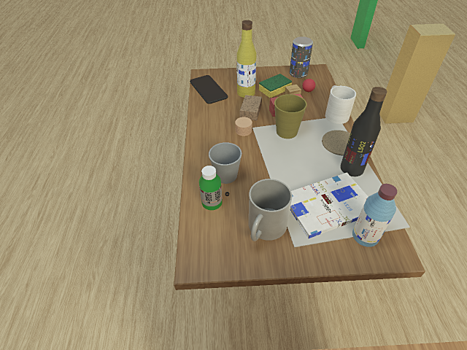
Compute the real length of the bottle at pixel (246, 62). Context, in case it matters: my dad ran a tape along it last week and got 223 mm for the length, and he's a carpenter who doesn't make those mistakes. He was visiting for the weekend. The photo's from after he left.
You said it's 223 mm.
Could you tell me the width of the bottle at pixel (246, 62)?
55 mm
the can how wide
66 mm wide.
